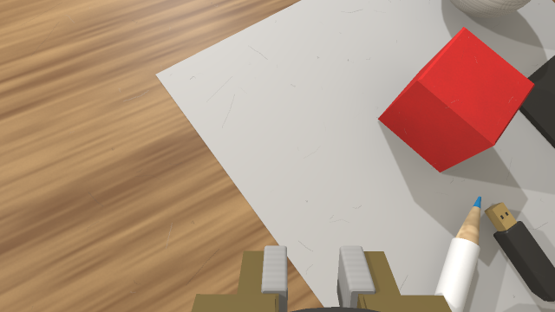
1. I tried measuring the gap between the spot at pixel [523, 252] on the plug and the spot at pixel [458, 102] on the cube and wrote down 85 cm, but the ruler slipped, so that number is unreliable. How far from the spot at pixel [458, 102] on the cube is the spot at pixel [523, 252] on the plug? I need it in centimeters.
8.3 cm
